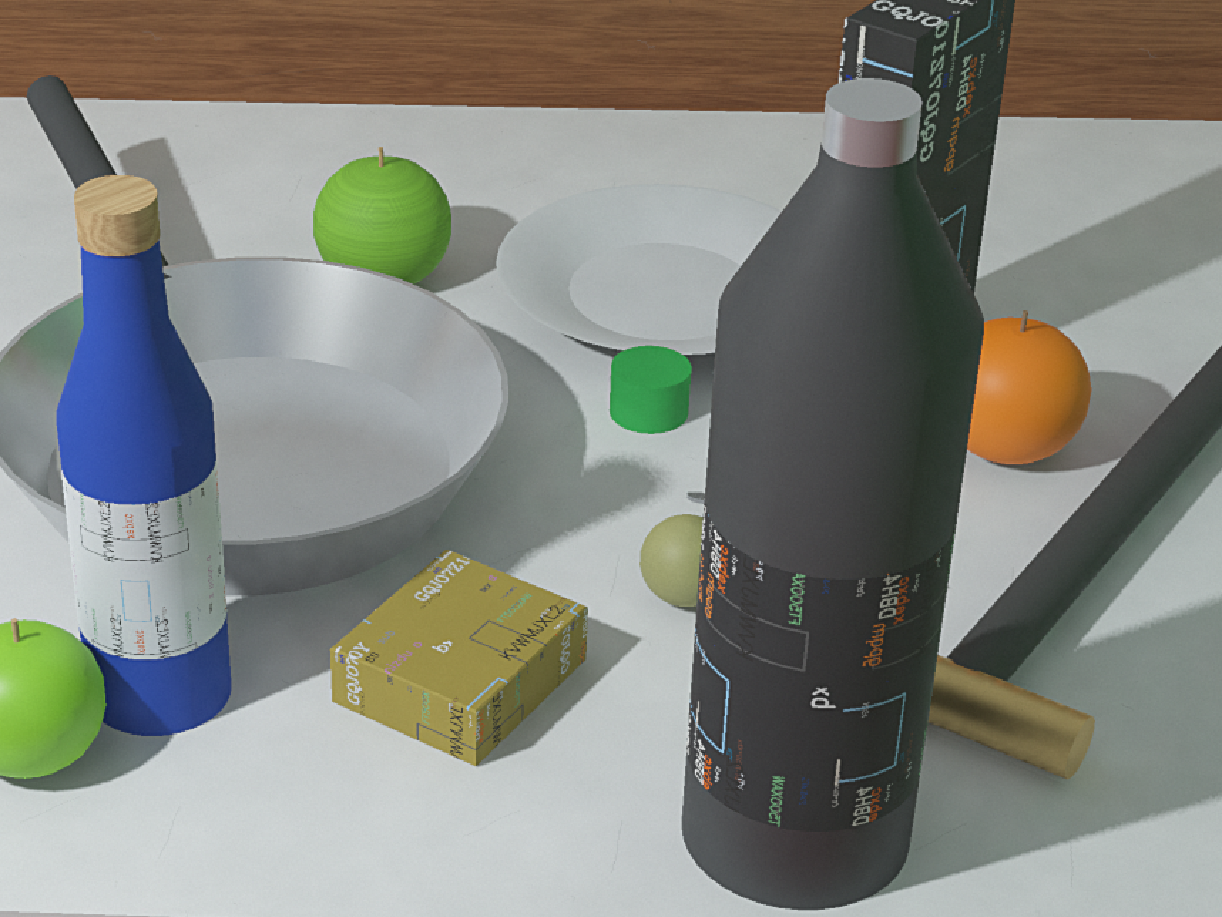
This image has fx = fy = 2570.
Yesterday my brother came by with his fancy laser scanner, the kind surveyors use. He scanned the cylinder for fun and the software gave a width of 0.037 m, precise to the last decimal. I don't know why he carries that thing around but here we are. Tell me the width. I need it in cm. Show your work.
Real size = 3.7 cm, as given
No estimate is needed, so the answer is 3.7 cm.
